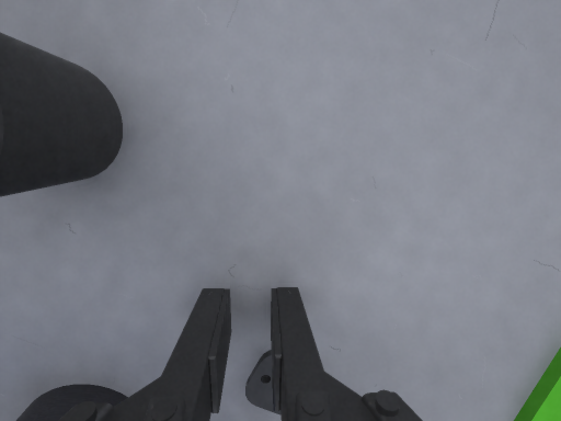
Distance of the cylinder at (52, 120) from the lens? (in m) 0.058 meters
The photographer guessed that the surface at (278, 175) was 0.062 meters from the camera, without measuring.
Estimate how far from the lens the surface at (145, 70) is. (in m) 0.085 meters
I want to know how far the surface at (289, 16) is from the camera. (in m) 0.084 meters
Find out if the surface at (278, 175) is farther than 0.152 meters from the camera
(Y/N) N
